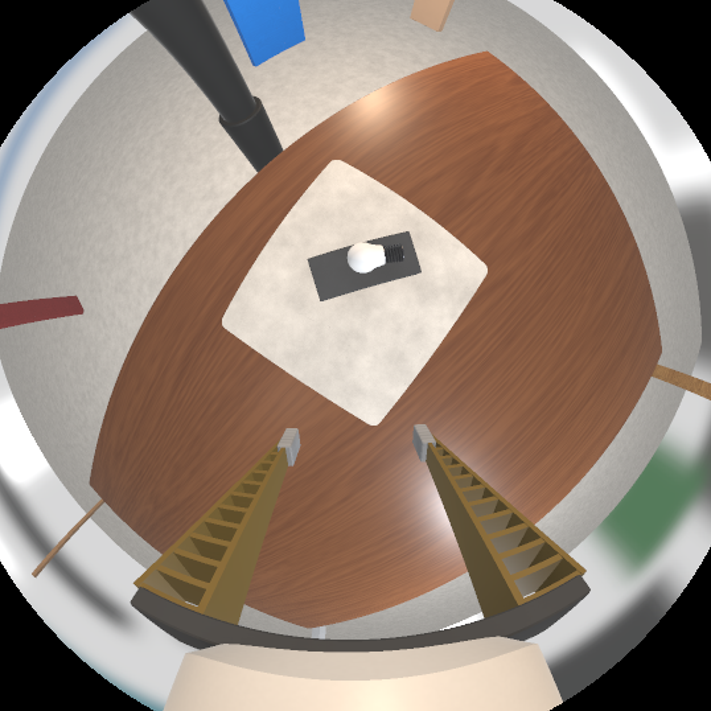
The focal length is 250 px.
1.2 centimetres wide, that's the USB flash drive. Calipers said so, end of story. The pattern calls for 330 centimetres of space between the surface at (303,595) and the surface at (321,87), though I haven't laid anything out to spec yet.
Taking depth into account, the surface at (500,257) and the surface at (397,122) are 31 centimetres apart.
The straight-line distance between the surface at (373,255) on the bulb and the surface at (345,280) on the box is 6 centimetres.
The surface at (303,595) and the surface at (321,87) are 236 centimetres apart.
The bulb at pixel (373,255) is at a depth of 30 centimetres.
